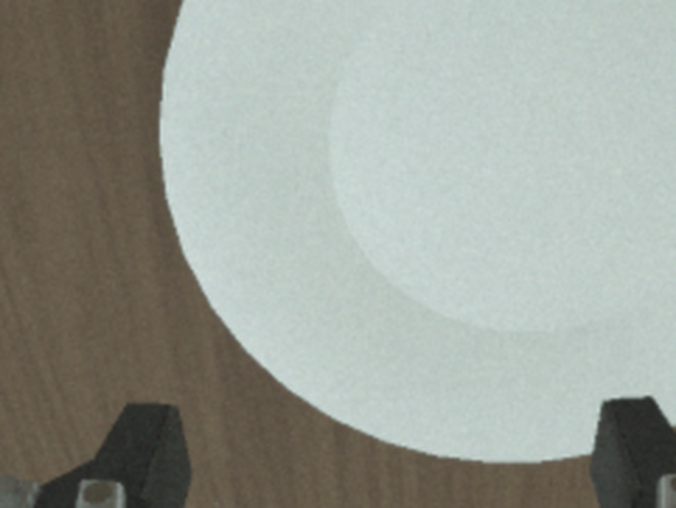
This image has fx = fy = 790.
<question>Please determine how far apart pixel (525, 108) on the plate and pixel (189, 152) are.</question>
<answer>10.2 cm.</answer>
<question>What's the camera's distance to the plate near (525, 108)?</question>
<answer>23.1 cm.</answer>
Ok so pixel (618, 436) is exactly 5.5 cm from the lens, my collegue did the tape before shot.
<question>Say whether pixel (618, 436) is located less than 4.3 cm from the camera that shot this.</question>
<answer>No.</answer>
